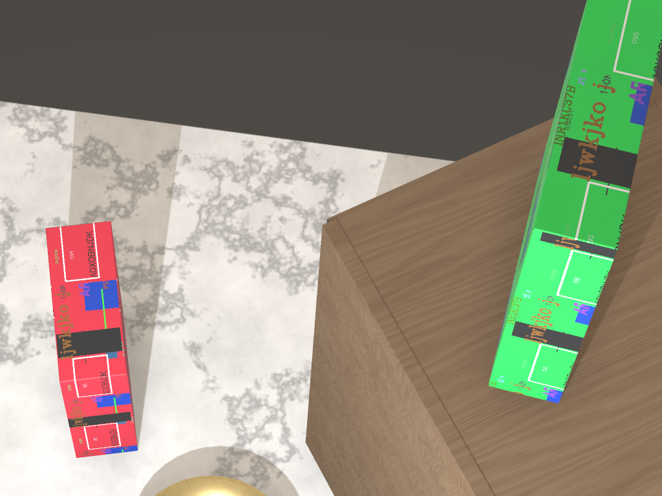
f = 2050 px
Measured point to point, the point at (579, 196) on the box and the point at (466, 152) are 1.72 m apart.
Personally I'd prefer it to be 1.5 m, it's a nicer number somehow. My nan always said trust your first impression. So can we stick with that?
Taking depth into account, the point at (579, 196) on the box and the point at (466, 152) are 1.72 m apart.
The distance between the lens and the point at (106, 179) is 2.2 m.
